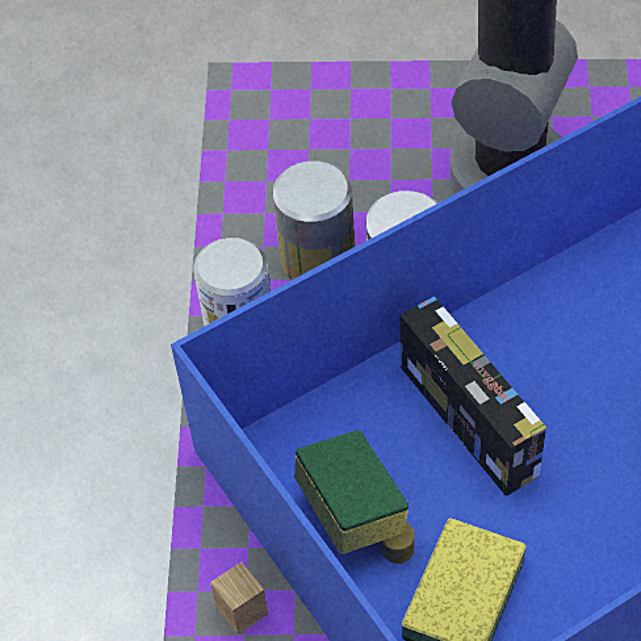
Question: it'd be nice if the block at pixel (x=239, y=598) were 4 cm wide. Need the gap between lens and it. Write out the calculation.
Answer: Actual size ≈ 4.2 cm
Opposite edges: (219, 611), (260, 584)
Size in pixels = √((260 − 219)² + (611 − 584)²) = 49 px
Focal length ≈ 1650 px
Distance from the camera = focal length × actual size ÷ size in pixels = 1650 × 4.2 ÷ 49 = 141.4 cm
